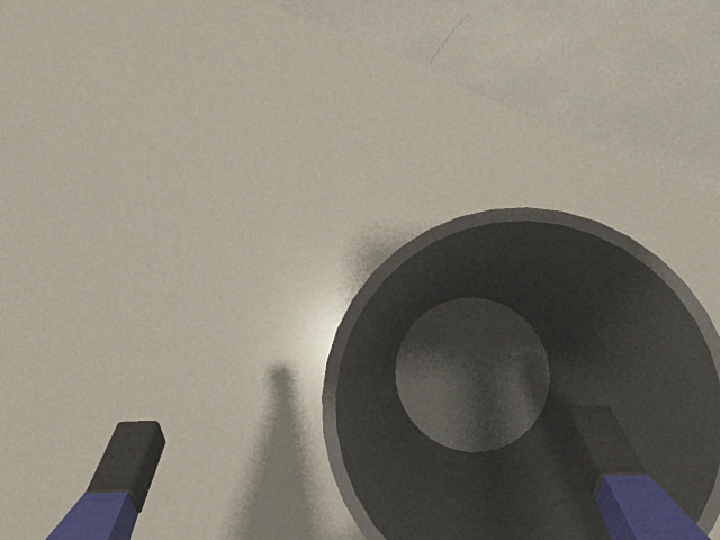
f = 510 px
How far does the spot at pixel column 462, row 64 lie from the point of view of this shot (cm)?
20cm.
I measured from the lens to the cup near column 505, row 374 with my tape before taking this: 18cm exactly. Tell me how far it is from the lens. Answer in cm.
18cm.
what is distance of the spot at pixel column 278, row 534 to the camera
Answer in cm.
18cm.
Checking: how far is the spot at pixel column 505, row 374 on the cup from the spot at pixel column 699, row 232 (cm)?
9cm.
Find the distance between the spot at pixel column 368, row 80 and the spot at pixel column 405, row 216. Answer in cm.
6cm.
